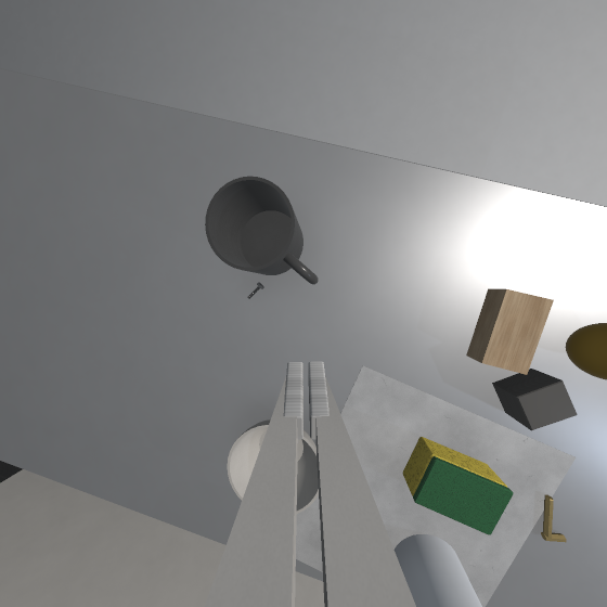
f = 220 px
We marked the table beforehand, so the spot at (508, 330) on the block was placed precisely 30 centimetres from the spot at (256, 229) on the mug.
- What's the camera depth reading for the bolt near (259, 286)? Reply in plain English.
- It's 26.5 centimetres away.
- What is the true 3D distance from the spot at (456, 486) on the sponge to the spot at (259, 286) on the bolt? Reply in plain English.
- Straight line: 30.8 centimetres.
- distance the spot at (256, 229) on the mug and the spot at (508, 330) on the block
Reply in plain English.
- 30 centimetres, as you mentioned.
